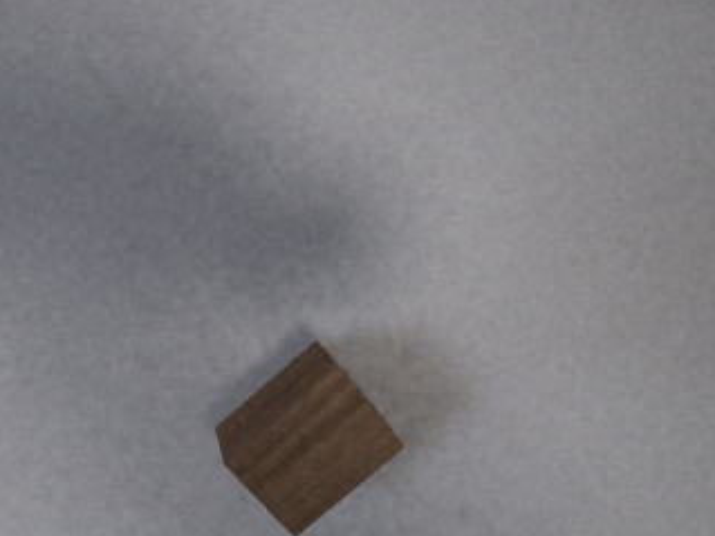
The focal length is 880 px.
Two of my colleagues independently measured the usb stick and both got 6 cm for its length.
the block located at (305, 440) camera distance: 23 cm
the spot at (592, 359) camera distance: 27 cm
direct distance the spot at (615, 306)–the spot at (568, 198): 4 cm
